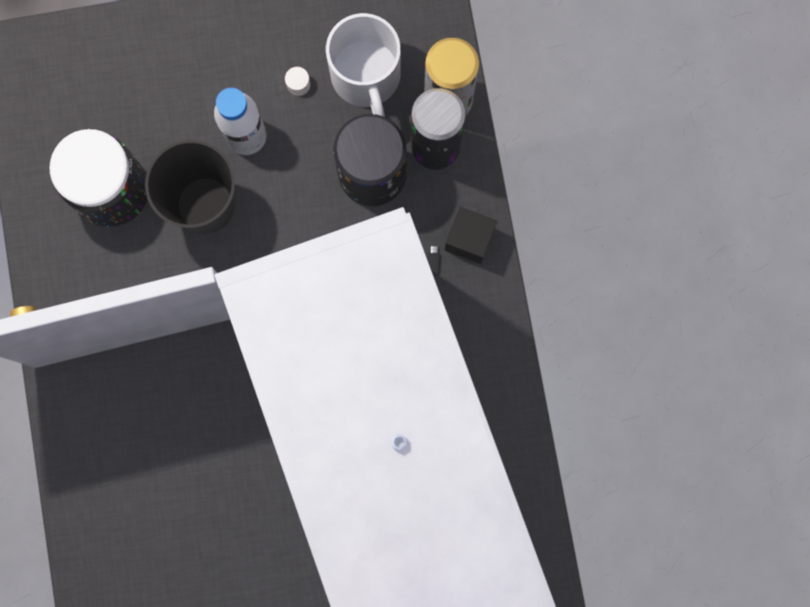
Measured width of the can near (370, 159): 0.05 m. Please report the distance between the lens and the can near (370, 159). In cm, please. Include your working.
Actual span = 5.0 cm (as stated)
Edges: (335, 160), (406, 160)
Apparent span = 406 - 335 = 71 px
Focal length: about 1310 px
Distance = focal length * actual span / apparent span = 1310 * 5.0 / 71 = 92.3 cm
